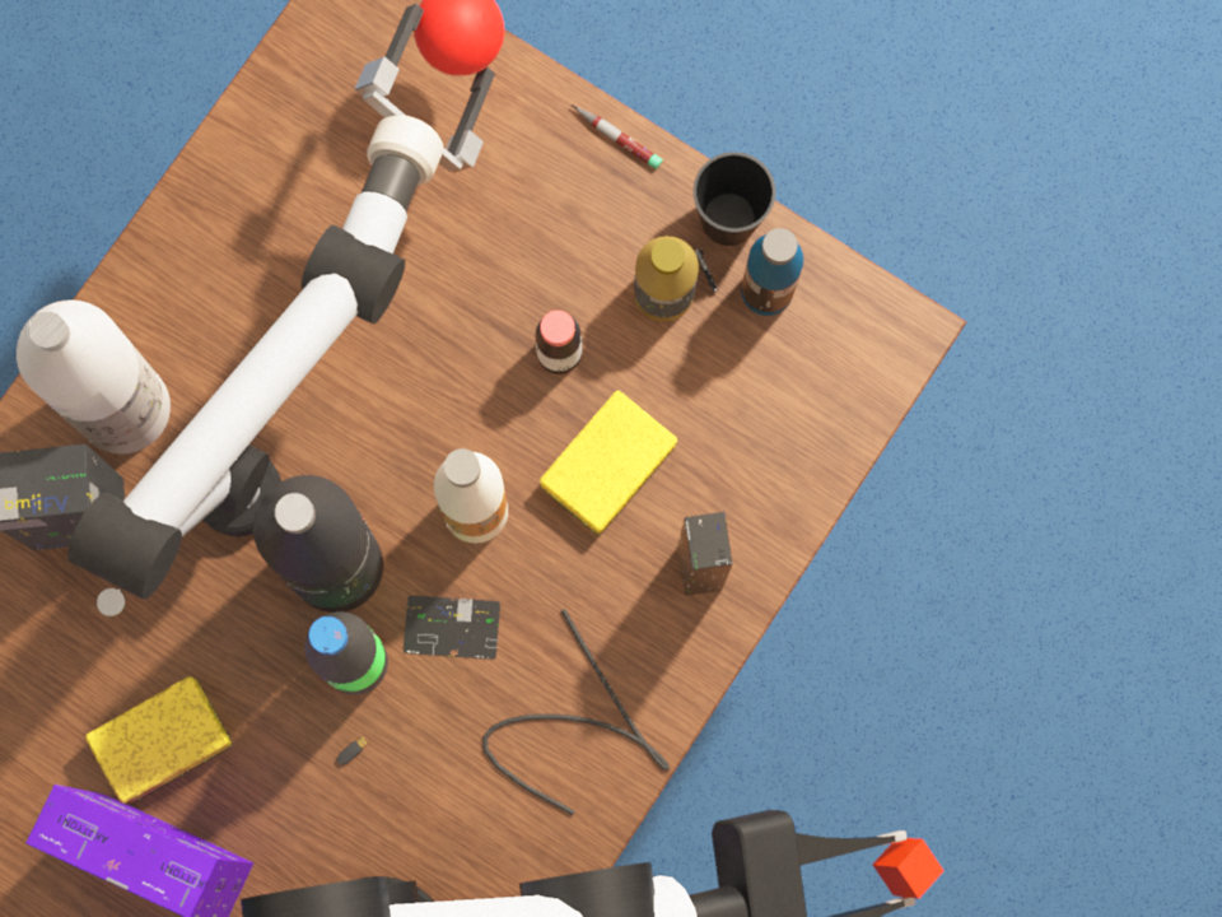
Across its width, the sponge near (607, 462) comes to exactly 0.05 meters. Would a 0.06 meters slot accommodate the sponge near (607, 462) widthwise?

Yes

